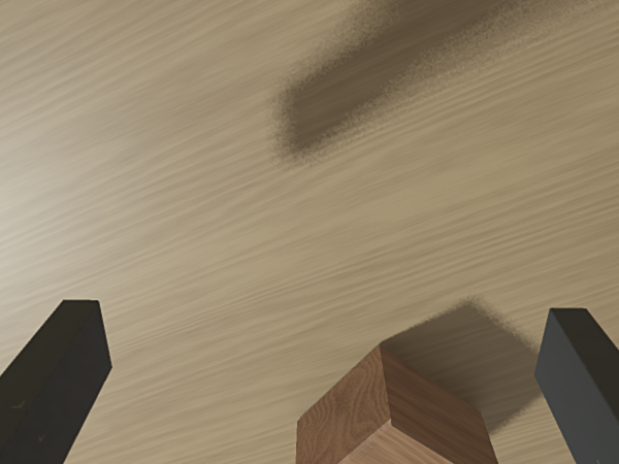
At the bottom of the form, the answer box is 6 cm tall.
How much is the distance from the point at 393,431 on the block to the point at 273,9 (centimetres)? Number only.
11.9

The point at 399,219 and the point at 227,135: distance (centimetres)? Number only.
5.6

